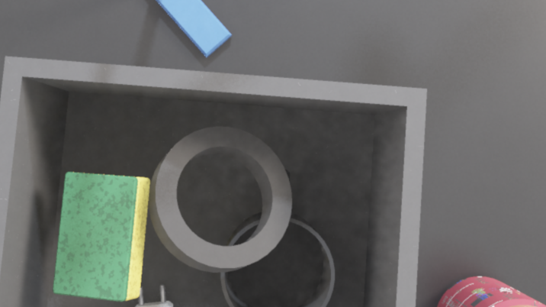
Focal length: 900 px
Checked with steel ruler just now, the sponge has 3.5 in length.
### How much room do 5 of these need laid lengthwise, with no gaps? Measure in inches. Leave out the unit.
17.5

